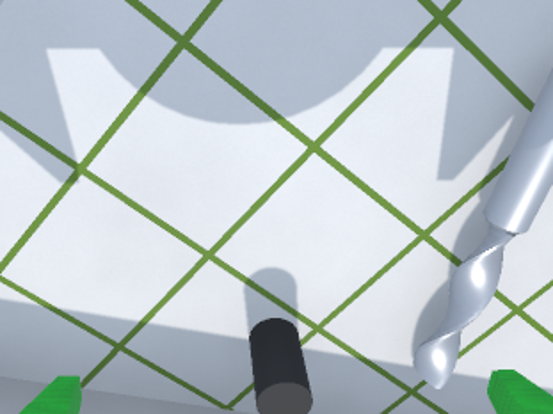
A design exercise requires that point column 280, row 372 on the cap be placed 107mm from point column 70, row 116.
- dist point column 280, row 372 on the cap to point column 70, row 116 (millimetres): 93
